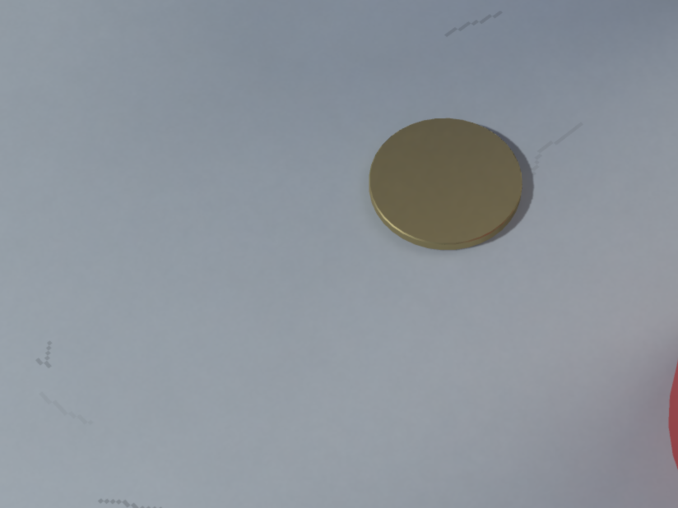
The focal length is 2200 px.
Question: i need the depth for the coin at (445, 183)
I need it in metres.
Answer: About 0.363 m

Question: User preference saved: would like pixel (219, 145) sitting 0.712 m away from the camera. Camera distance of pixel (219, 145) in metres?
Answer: About 0.37 m

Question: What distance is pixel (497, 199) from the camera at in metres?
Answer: About 0.361 m

